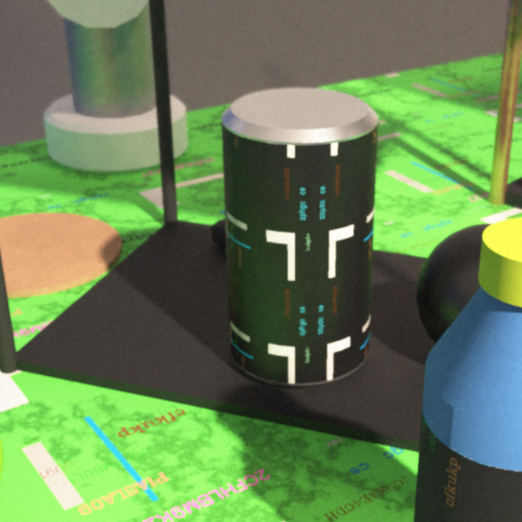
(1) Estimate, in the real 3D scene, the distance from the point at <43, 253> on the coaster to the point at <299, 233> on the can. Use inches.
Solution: ~8.7 in
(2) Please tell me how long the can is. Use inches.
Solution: ~5.2 in
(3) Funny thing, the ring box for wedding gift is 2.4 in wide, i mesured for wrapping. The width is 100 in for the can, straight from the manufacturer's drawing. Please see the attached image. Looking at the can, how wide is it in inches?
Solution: It looks closer to 2.5 in, so I'd double-check that 100 in.
